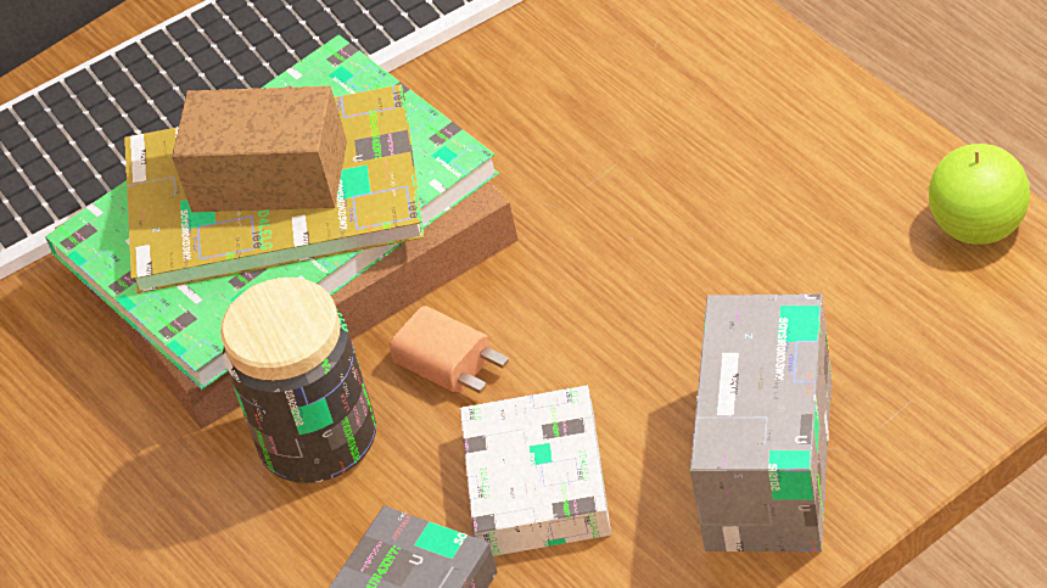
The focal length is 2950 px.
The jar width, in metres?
0.07 m or so.

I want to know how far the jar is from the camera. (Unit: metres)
Somewhere near 1.65 m.

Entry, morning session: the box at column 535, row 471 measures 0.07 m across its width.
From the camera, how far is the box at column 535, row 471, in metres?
That's 1.54 m.

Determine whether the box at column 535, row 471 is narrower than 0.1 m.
yes

